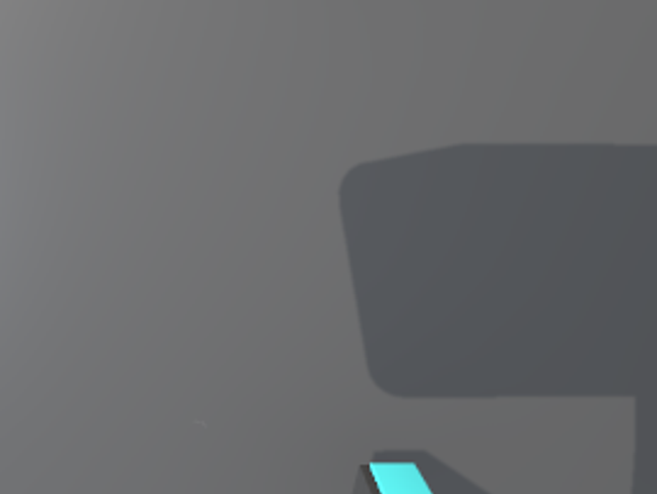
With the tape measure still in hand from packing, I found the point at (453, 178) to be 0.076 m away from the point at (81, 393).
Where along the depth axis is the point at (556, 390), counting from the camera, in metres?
The depth is 0.132 m.
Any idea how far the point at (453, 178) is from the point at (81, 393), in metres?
It comes to 0.076 m.
